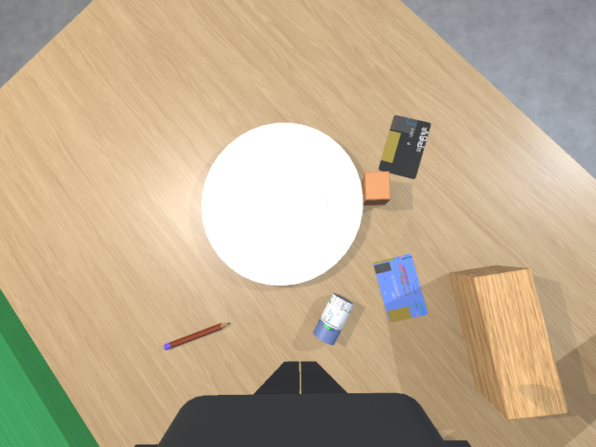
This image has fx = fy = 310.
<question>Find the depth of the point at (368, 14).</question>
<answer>477mm</answer>
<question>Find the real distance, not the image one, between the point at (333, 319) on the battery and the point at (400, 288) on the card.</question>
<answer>105mm</answer>
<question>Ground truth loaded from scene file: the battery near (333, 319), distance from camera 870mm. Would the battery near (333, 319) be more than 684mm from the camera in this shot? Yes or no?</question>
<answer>Yes</answer>
